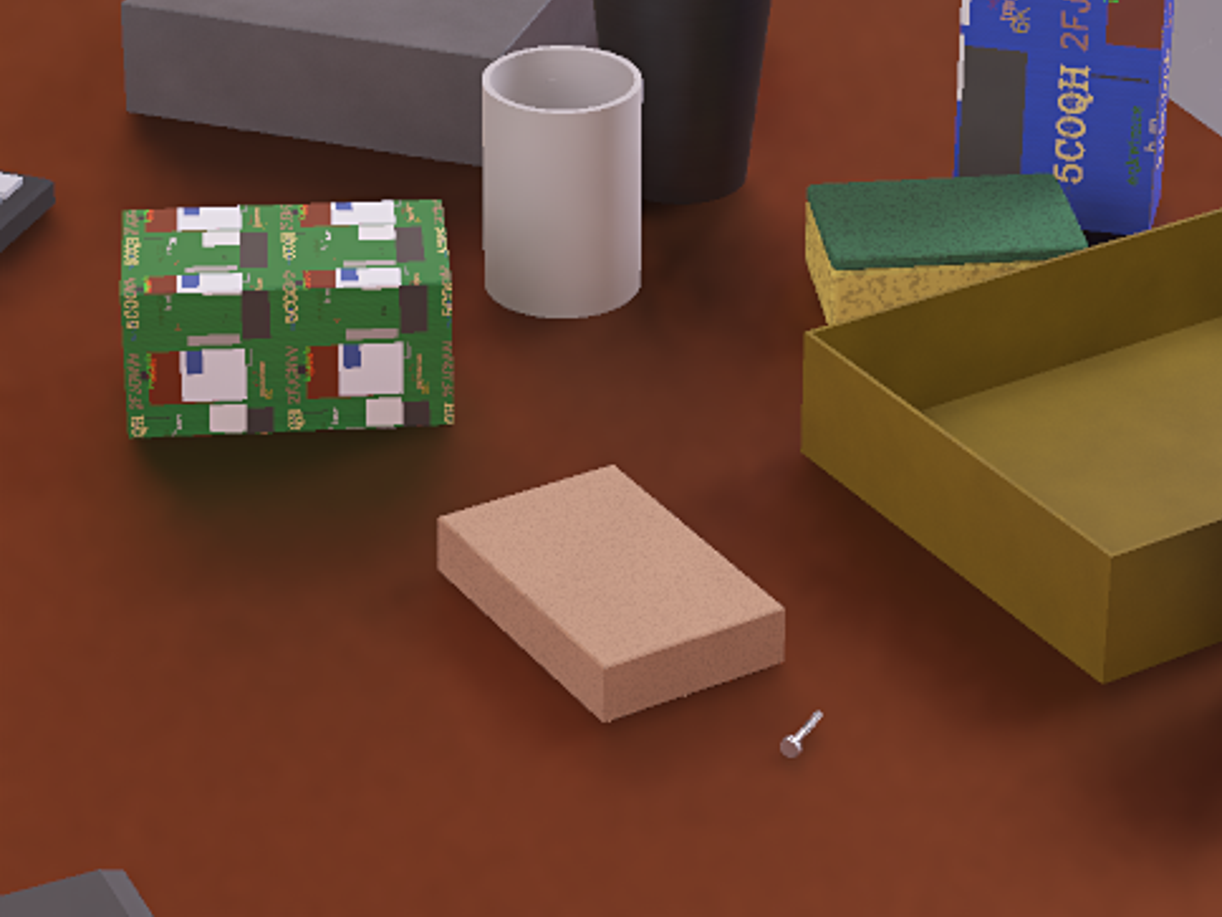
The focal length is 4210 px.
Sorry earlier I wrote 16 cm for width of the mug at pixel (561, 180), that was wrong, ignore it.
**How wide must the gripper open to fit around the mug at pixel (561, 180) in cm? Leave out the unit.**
6

